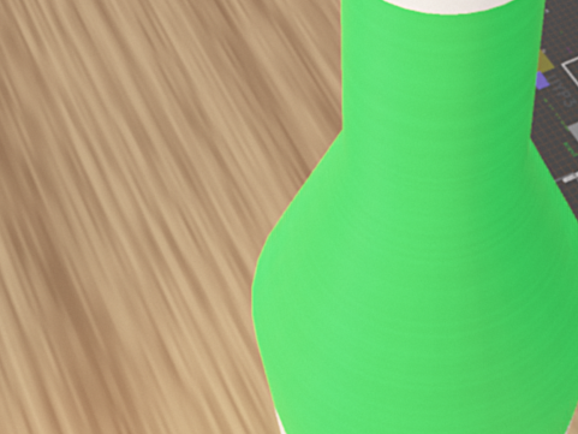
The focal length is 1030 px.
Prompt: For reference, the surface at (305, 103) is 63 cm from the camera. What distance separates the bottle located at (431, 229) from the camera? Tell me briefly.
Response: 21.7 cm.

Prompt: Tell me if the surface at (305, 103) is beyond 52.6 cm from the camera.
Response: Yes

